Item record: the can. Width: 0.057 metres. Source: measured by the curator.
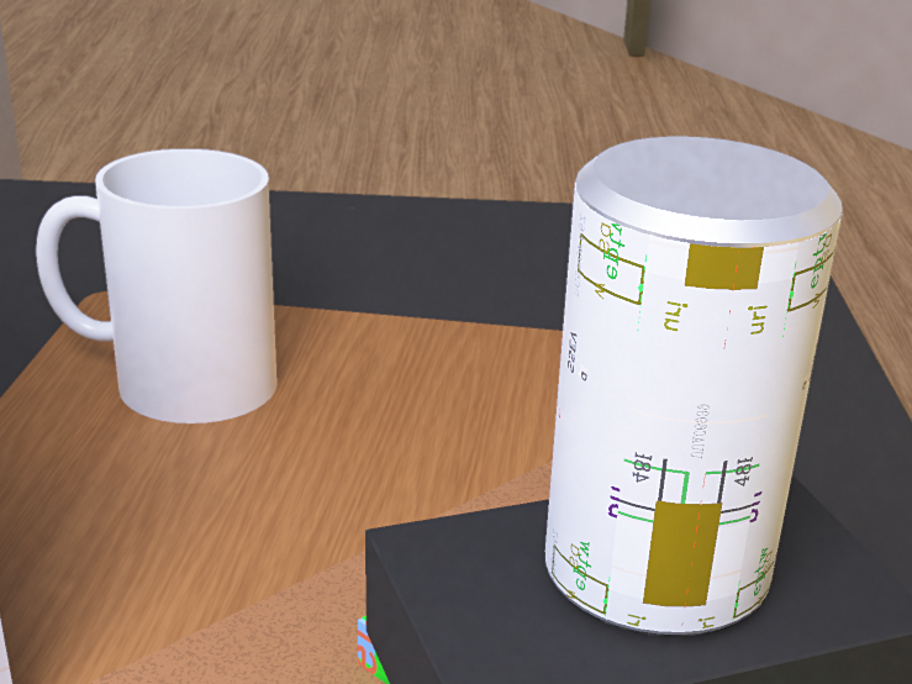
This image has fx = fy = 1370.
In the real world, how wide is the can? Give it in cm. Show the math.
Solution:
Real span ≈ 5.7 cm (from the question)
No estimate is needed, so the answer is 5.7 cm.
